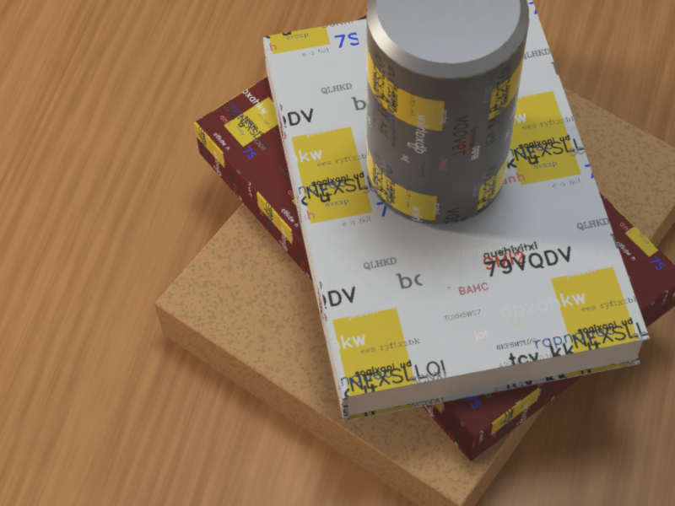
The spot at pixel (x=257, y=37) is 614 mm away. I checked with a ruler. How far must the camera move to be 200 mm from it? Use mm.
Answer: 414
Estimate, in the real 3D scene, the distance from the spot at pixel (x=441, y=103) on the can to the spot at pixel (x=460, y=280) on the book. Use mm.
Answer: 77
